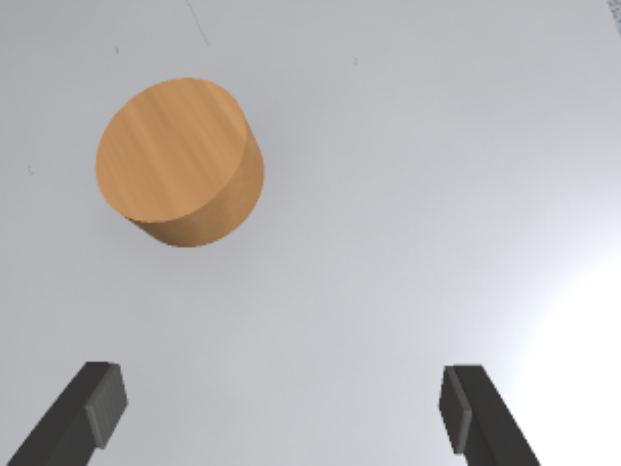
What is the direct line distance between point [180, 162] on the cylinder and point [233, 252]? 3.3 cm
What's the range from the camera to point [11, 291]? 15.8 cm
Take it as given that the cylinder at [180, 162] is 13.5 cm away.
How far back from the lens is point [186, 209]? 13 cm
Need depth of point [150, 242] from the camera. 15.6 cm
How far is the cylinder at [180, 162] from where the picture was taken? 13.5 cm
